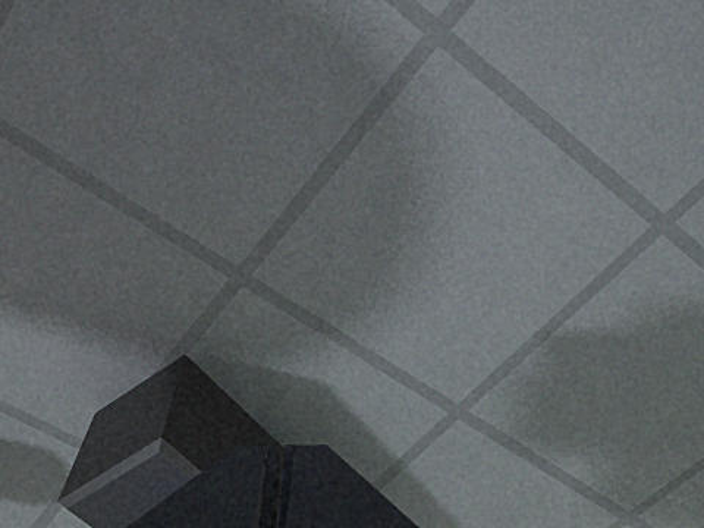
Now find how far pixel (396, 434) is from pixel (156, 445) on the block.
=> 55 mm
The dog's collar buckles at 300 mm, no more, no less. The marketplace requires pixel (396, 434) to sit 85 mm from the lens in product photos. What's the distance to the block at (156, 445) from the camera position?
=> 113 mm
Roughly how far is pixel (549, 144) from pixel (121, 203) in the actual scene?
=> 75 mm
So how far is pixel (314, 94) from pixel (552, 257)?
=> 54 mm
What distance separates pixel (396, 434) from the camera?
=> 147 mm
